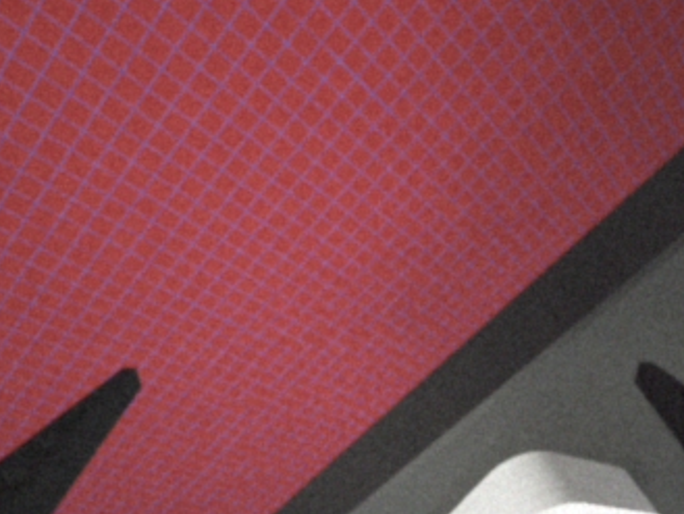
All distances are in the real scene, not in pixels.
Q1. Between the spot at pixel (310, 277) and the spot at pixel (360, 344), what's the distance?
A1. 254 mm.

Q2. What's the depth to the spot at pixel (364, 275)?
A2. 1046 mm.

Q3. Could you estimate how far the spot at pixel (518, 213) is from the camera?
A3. 1024 mm.

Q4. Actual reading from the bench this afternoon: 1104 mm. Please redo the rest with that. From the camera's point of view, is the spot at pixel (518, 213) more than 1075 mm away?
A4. Yes.

